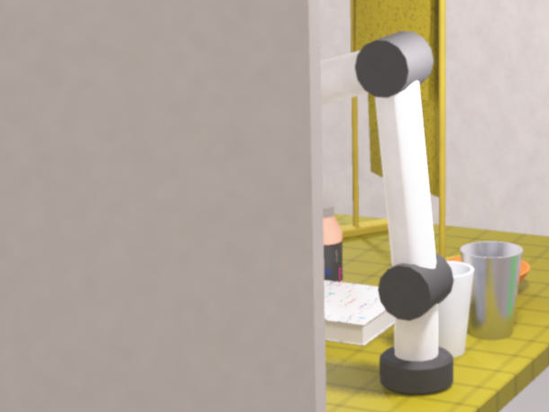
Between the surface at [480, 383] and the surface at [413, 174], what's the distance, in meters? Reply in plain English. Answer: Going straight from the surface at [480, 383] to the surface at [413, 174] covers 0.26 m.
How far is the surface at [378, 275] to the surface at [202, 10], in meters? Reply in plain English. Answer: Going straight from the surface at [378, 275] to the surface at [202, 10] covers 0.97 m.
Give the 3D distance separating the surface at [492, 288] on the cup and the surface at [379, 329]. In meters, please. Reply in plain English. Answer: The vector from the surface at [492, 288] on the cup to the surface at [379, 329] has a length of 0.15 m.
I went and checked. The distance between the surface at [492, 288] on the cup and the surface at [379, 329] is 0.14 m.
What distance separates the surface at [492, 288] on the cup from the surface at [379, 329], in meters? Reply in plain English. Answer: The 3D distance between the surface at [492, 288] on the cup and the surface at [379, 329] comes to 0.14 m.
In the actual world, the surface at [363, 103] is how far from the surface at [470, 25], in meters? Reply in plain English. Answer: A straight line from the surface at [363, 103] to the surface at [470, 25] would be 0.45 m long.
